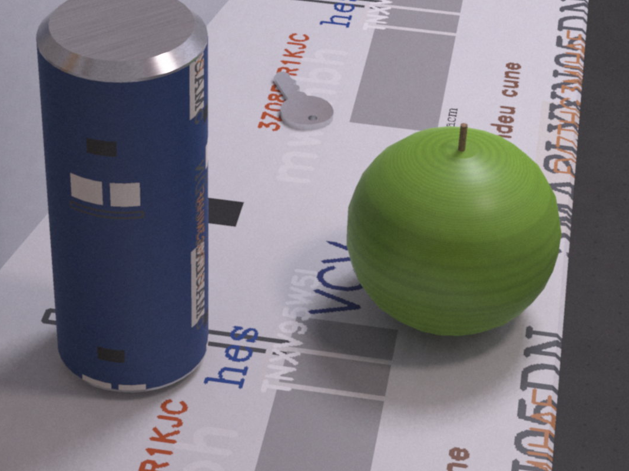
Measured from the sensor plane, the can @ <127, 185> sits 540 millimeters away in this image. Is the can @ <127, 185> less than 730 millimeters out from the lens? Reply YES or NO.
YES
